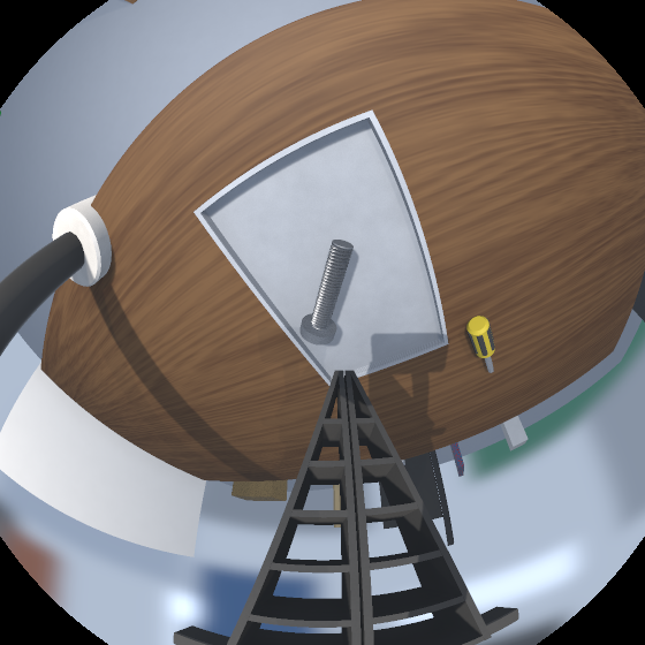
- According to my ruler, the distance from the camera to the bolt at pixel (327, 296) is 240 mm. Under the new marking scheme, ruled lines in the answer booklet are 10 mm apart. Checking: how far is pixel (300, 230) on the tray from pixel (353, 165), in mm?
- 82 mm
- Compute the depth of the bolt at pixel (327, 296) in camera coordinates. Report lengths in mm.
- 240 mm
